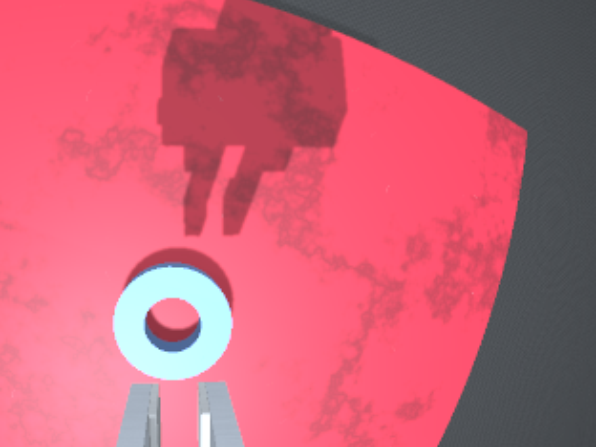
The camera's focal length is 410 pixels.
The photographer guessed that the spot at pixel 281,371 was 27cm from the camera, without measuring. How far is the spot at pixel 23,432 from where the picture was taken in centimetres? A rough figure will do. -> Approximately 20cm.
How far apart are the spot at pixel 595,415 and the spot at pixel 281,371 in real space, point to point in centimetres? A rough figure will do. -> Just about 219cm.
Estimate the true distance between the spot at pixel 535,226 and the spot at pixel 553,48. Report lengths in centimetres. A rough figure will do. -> Roughly 70cm.
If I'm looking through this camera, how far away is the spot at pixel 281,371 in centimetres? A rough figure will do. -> 25cm from the camera.
